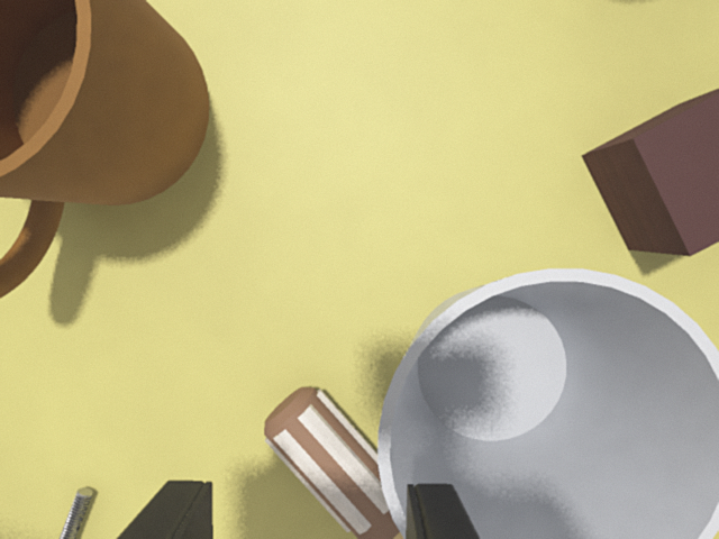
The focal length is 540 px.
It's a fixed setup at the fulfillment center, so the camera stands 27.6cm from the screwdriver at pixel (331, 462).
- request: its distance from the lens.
27.6cm
